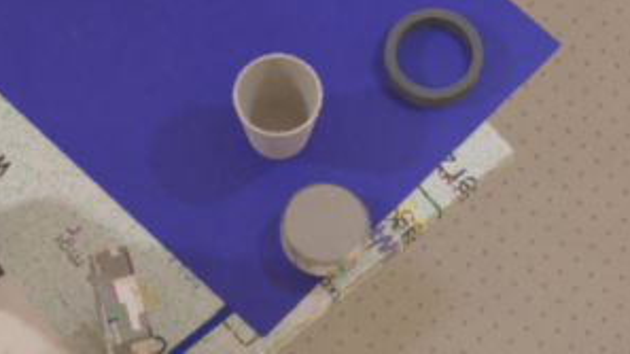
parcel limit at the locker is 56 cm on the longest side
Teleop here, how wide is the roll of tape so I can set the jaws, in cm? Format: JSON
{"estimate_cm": 9}

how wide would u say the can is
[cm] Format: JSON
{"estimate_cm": 8}

